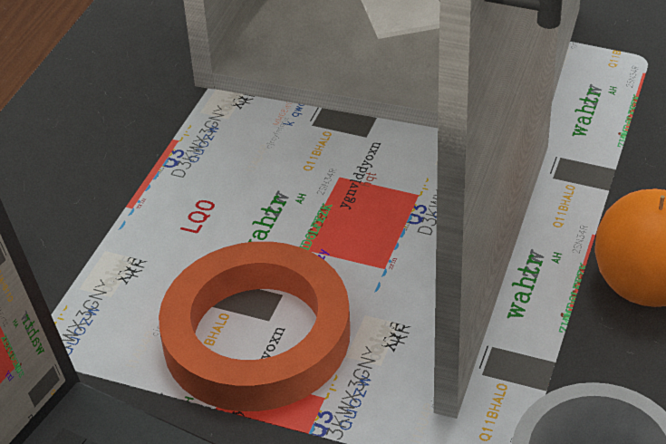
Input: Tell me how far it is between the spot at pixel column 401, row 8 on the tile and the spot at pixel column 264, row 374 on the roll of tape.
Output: Roughly 36.5 centimeters
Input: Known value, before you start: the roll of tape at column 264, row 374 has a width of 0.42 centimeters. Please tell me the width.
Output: I think there's been a mix-up: it looks like 11 centimeters, not 0.42 centimeters.
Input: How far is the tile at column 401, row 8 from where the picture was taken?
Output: Roughly 106.4 centimeters
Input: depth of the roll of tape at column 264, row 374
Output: Roughly 78.6 centimeters
